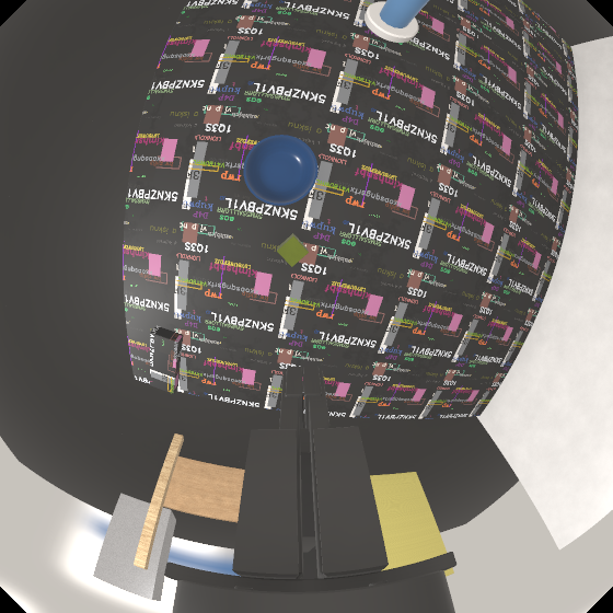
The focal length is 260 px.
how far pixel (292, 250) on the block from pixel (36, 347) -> 202.7 centimeters
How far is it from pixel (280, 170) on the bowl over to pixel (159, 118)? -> 21.8 centimeters
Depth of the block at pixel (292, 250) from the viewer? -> 34.6 centimeters
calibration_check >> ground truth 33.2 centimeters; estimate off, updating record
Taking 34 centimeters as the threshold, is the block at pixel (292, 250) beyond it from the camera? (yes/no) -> no
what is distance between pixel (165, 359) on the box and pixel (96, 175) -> 97.6 centimeters
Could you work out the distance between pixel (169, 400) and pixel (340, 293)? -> 125.5 centimeters
